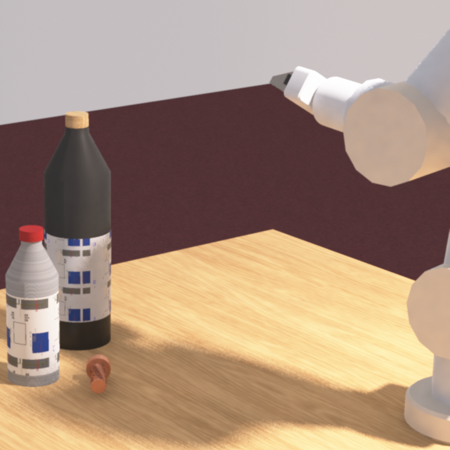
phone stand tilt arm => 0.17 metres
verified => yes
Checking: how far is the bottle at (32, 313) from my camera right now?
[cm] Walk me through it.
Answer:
Actual size ≈ 6.4 cm
Opposite edges: (6, 306), (58, 305)
Size in the image = sqrt((58 - 6)^2 + (306 - 305)^2) = 52 px
Focal length ≈ 1530 px
Distance = focal length * actual size / size in the image = 1530 * 6.4 / 52 = 188.3 cm
